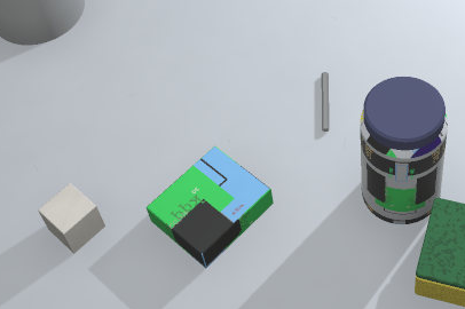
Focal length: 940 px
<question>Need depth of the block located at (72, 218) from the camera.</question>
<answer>About 78.7 cm.</answer>
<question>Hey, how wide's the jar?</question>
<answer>About 6.5 cm.</answer>
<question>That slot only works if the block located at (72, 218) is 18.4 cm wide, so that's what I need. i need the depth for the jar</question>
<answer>About 71 cm.</answer>
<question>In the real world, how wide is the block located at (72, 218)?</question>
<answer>About 4 cm.</answer>
